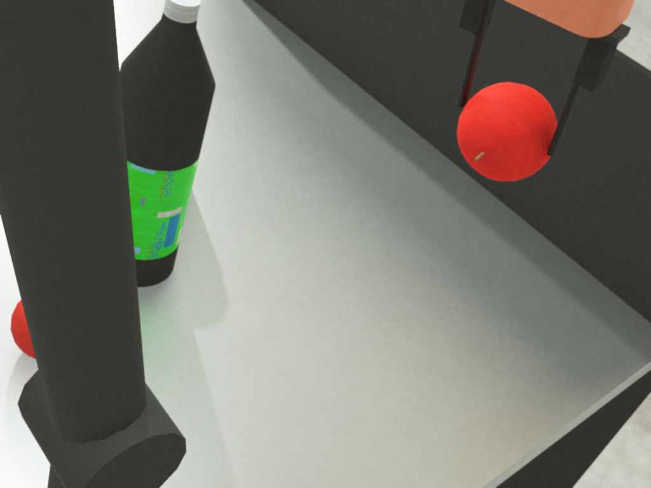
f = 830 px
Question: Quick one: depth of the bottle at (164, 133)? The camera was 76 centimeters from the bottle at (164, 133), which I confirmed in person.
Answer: The depth is 76 centimeters.

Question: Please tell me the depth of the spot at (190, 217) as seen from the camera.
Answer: 99.3 centimeters.

